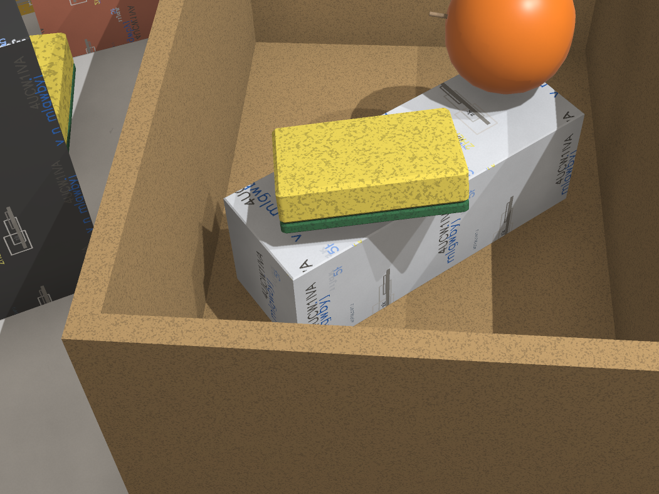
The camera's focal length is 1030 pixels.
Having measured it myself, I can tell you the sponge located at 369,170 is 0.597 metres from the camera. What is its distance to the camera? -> No need to estimate: it's 0.597 metres.
